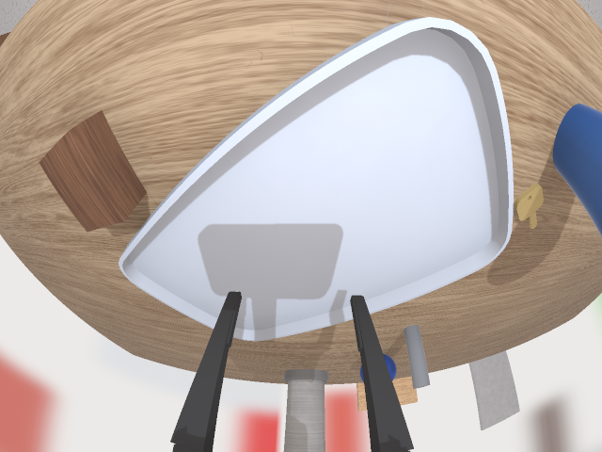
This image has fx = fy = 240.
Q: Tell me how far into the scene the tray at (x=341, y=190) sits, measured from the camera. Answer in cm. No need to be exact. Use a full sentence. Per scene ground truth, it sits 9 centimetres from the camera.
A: The camera is separated from the tray at (x=341, y=190) by 9 centimetres.
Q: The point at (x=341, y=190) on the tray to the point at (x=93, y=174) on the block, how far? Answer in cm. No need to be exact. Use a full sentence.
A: The segment joining the point at (x=341, y=190) on the tray and the point at (x=93, y=174) on the block has a length of 10 centimetres.
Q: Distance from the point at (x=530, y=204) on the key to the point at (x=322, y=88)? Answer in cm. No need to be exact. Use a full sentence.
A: Measured in 3D, the distance from the point at (x=530, y=204) on the key to the point at (x=322, y=88) is 13 centimetres.
